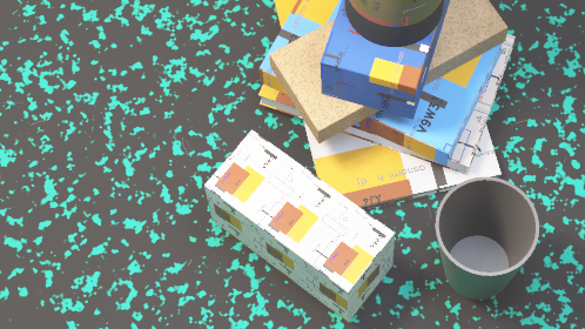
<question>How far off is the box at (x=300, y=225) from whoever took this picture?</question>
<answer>approx. 4.5ft</answer>
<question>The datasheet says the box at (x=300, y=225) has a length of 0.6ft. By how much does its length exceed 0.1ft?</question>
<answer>0.5ft</answer>
